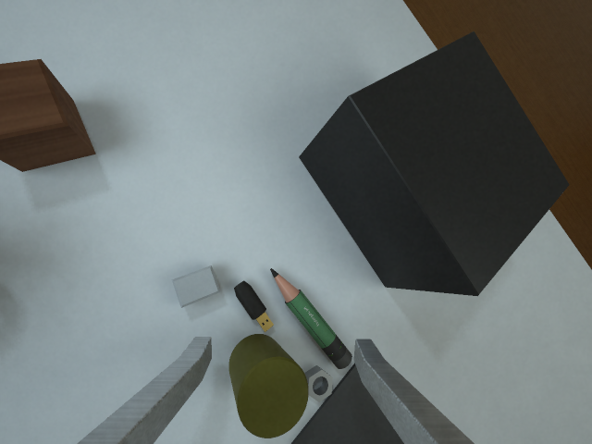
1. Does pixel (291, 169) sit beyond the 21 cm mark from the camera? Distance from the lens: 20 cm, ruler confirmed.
no
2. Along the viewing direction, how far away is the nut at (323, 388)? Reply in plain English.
That's 17.5 cm.
